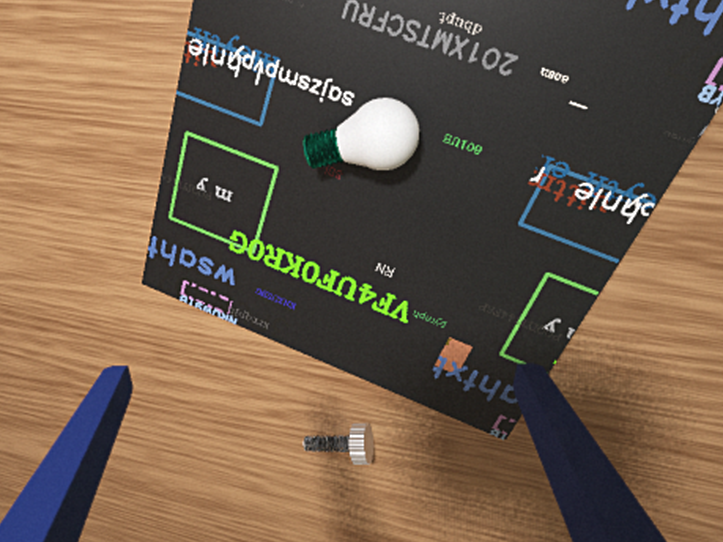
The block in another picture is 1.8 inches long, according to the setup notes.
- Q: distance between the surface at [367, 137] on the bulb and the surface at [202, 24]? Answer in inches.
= 3
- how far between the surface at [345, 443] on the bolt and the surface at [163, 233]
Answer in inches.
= 5
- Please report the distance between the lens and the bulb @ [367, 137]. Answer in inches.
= 7
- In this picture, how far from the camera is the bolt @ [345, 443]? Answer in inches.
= 11
